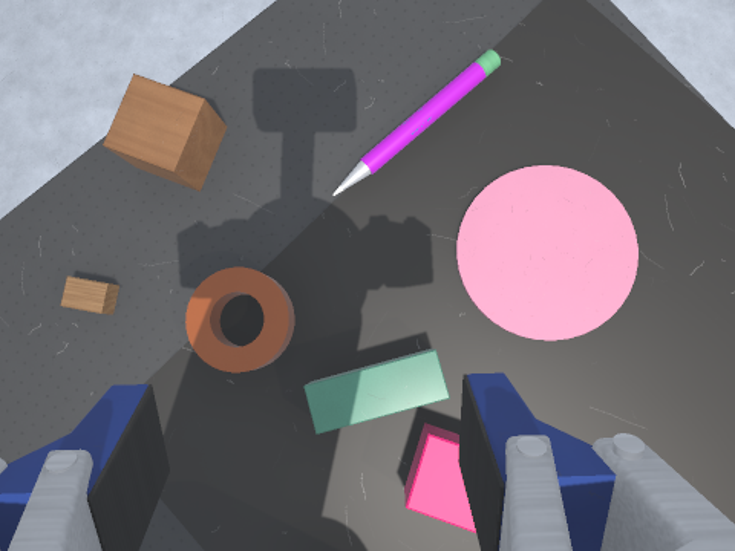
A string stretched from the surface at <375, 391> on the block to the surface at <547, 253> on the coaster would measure 130 millimeters.
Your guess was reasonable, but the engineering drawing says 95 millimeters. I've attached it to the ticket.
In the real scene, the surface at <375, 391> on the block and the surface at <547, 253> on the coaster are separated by 95 millimeters, point to point.
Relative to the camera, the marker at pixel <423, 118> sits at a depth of 249 millimeters.
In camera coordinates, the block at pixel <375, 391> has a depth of 221 millimeters.
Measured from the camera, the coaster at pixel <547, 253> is 245 millimeters away.
